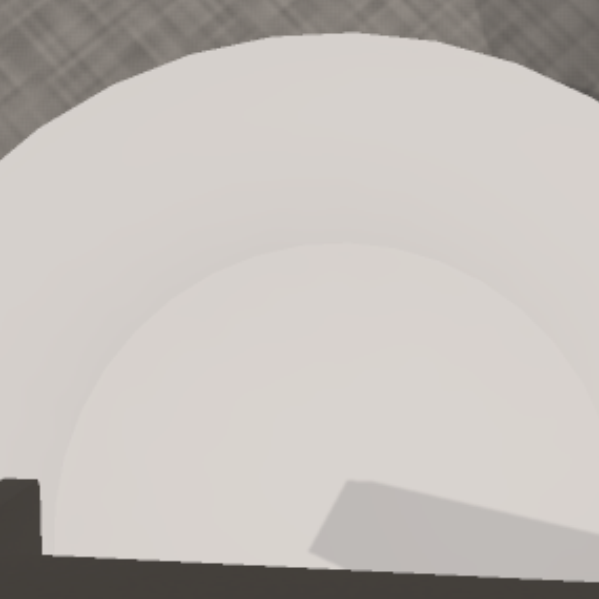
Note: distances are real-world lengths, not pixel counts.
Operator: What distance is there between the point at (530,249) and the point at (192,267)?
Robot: 7.2 cm
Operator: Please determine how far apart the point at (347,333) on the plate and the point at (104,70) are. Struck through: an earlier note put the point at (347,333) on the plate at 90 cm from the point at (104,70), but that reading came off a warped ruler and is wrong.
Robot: 8.4 cm
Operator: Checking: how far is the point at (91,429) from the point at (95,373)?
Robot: 1.2 cm
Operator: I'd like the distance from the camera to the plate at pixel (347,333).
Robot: 18.8 cm
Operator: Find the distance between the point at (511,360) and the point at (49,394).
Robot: 9.7 cm
